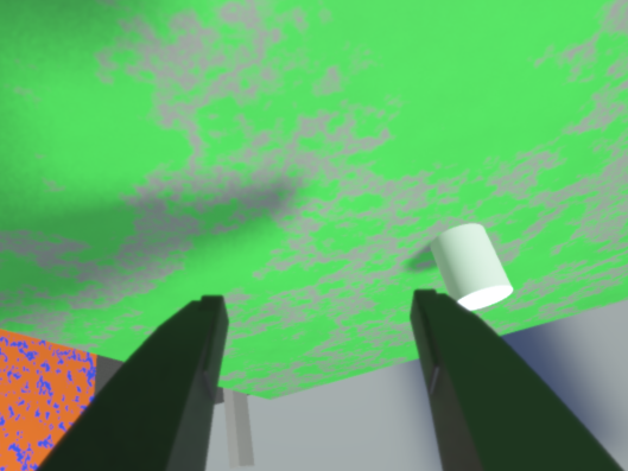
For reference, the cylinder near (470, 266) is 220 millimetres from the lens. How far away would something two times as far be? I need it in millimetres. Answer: 440 millimetres
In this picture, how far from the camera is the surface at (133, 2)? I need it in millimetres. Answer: 99 millimetres
